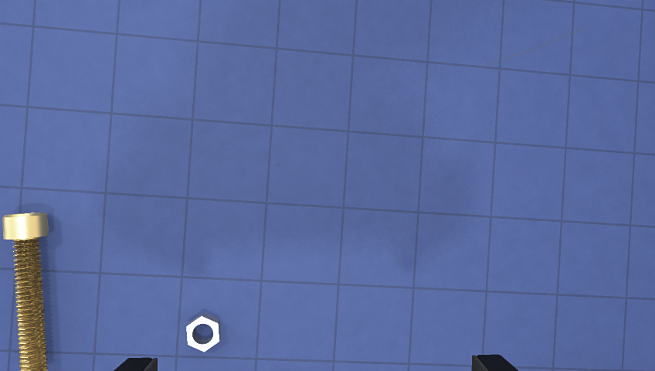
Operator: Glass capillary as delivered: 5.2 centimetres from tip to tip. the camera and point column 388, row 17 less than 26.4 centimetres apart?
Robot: Yes.
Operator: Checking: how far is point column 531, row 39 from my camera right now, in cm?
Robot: It's roughly 23.1 centimetres from the lens.
